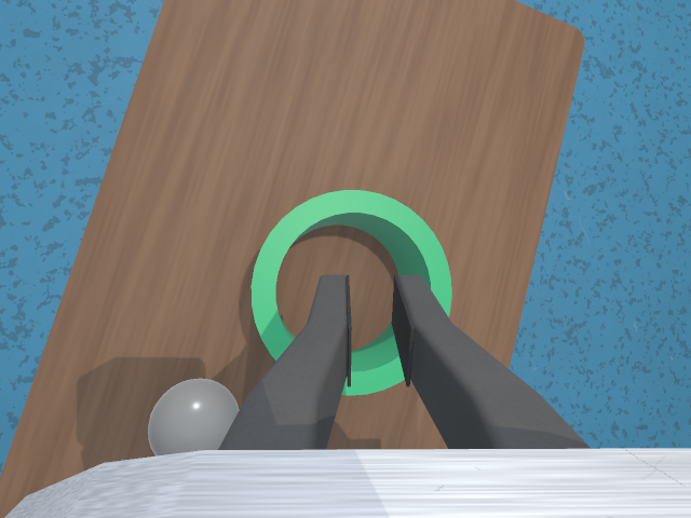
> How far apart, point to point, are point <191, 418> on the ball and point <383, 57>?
approximately 22.9cm
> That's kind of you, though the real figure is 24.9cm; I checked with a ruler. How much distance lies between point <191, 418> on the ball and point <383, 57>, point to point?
24.9cm
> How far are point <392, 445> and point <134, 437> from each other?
approximately 15.7cm
